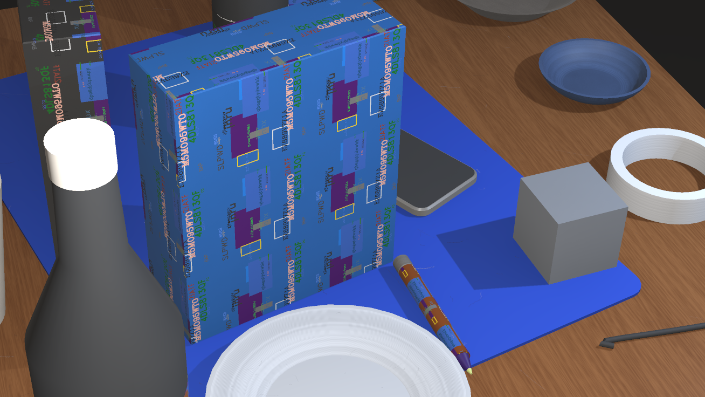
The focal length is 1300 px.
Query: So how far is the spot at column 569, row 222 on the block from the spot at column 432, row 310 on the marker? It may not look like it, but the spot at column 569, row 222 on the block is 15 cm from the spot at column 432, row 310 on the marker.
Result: 15 cm.
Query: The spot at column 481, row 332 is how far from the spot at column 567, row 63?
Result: 46.9 cm.
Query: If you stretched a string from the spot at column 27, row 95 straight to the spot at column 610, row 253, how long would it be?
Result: 67.4 cm.
